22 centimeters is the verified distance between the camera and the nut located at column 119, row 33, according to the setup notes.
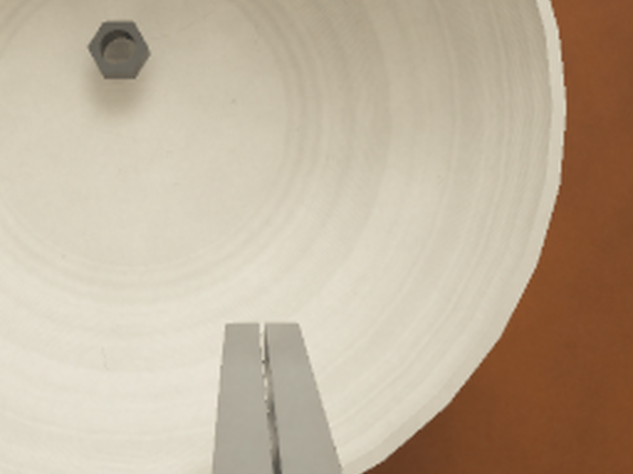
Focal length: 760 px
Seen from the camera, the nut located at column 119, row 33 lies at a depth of 22 centimeters.
